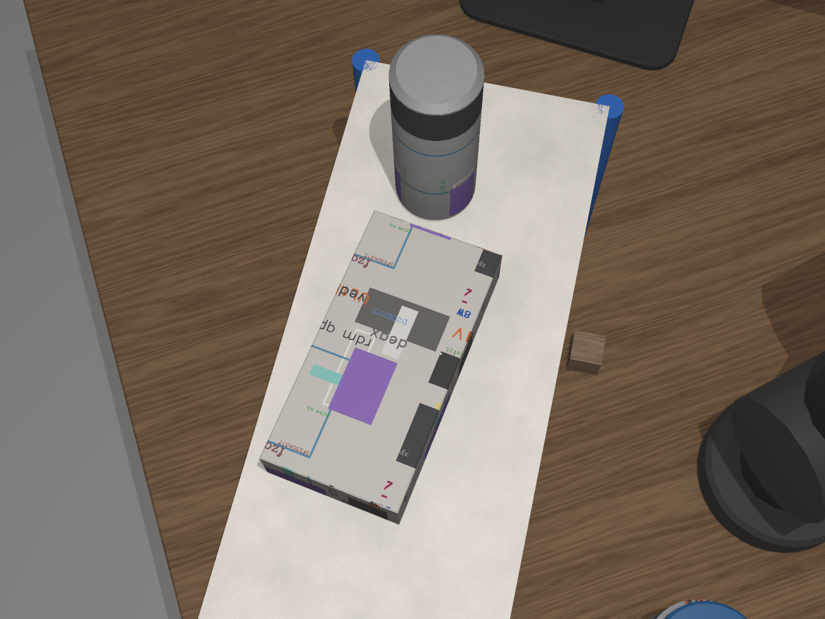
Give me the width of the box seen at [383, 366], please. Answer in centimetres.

About 8.8 centimetres.

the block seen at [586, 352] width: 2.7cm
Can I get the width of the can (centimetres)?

About 5 centimetres.

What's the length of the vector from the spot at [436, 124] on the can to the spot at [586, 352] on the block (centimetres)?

About 35.2 centimetres.

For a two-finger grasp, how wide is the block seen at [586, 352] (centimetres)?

2.7 centimetres.

